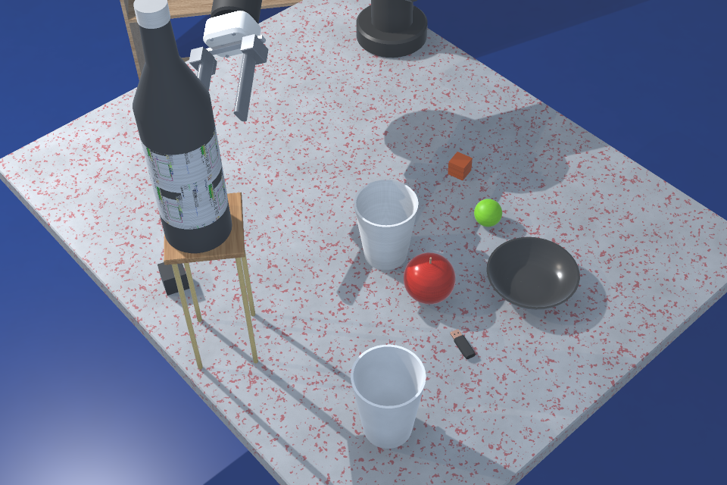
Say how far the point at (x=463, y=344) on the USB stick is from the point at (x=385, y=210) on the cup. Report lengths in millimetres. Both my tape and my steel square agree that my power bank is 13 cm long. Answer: 221
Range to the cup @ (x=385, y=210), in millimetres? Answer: 1340
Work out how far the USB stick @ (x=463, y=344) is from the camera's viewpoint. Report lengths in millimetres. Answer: 1247
